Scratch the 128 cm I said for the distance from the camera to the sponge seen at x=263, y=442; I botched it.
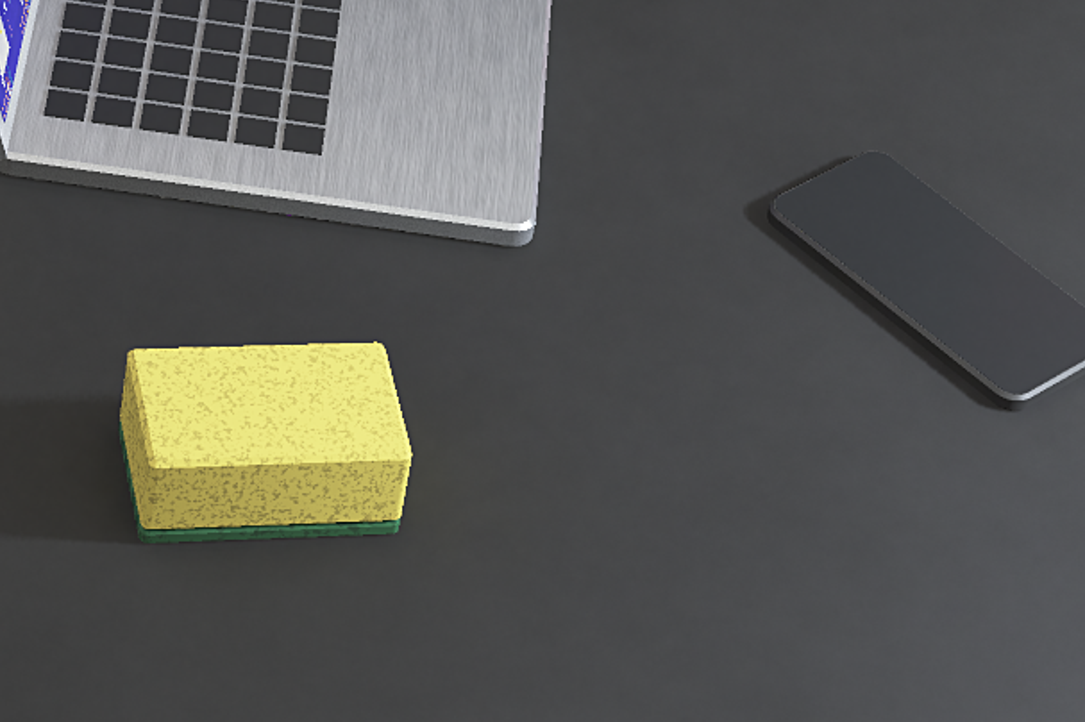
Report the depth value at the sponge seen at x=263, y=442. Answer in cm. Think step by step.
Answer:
Real span ≈ 7.1 cm
Opposite edges: (261, 345), (267, 536)
Span in the image = √((267 - 261)² + (536 - 345)²) = 191 px
Focal length ≈ 4720 px
Depth = focal length · real span / span in the image = 4720 · 7.1 / 191 = 175.5 cm
